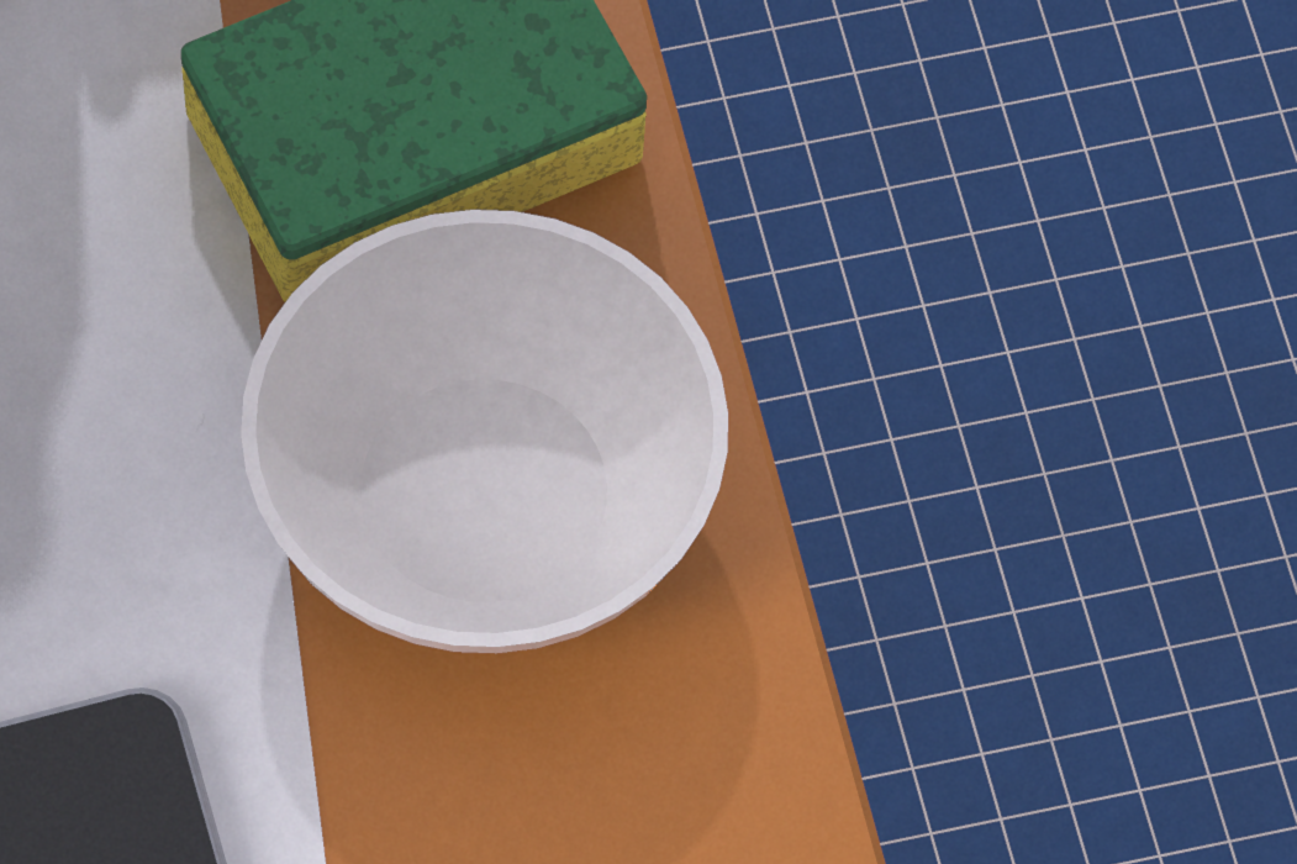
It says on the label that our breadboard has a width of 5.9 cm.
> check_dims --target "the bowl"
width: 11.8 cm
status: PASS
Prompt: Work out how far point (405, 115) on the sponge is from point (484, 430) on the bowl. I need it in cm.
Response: 8.2 cm.

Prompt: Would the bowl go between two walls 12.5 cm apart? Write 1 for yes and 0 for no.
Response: 1

